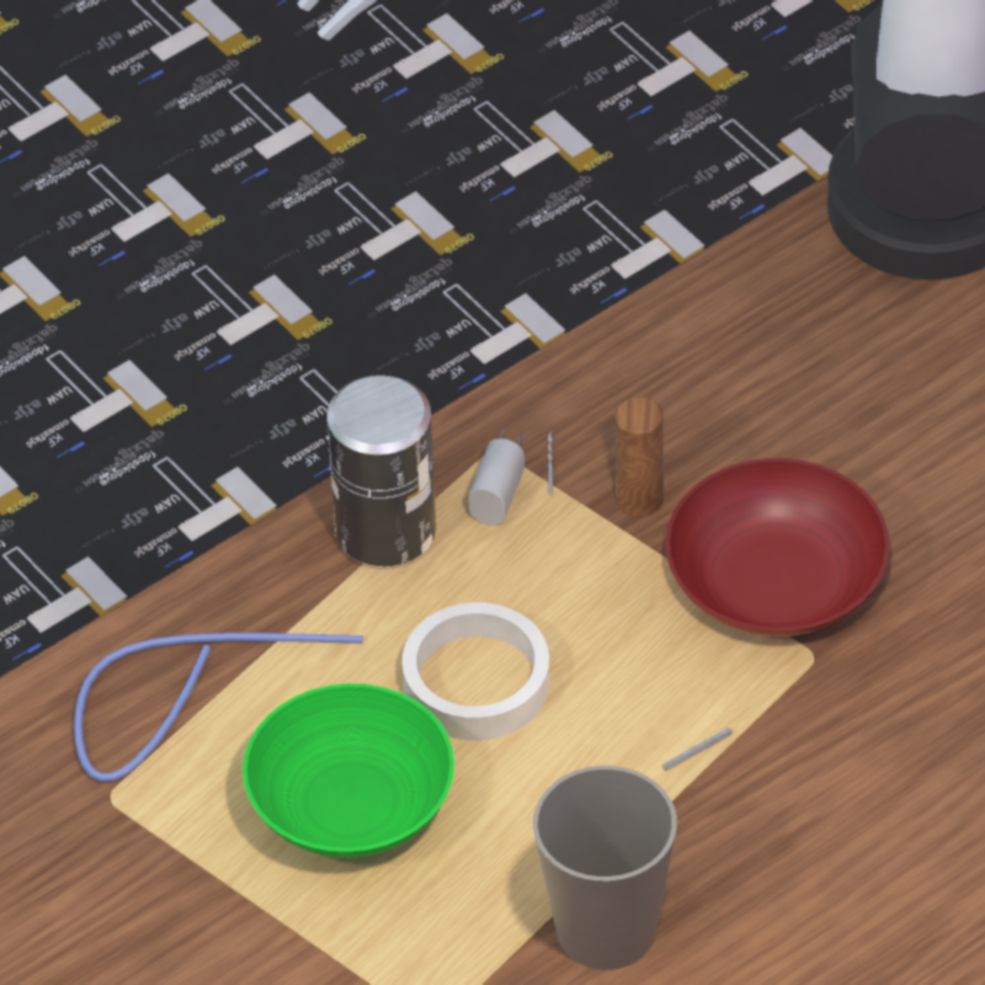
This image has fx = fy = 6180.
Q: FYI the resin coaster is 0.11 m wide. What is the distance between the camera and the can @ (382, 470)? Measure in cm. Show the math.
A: Actual span ≈ 6.5 cm
Endpoints: (332, 474), (432, 468)
Span in pixels = √((432 − 332)² + (474 − 468)²) = 100 px
Distance from the camera = focal length × actual span ÷ span in pixels = 6180 × 6.5 ÷ 100 = 401.7 cm
